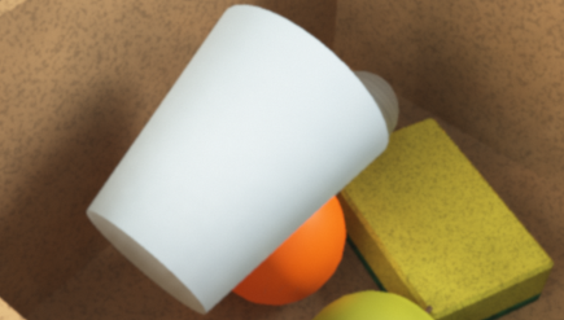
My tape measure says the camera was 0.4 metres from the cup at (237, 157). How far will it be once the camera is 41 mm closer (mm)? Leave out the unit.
359
